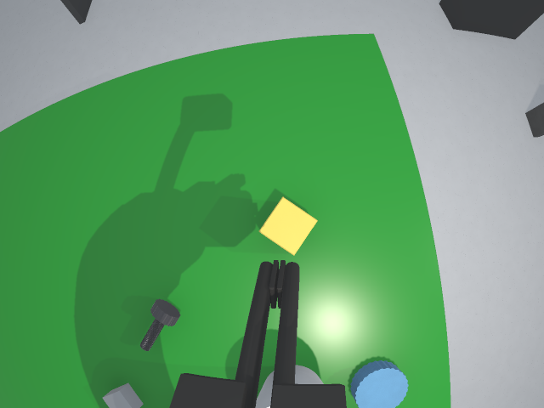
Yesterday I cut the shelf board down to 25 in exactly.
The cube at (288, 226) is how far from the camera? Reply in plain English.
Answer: It's about 10 in away.
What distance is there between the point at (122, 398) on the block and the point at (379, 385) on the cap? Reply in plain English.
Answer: About 11 in.
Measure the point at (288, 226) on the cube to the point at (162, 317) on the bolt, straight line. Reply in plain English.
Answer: 6 in or so.
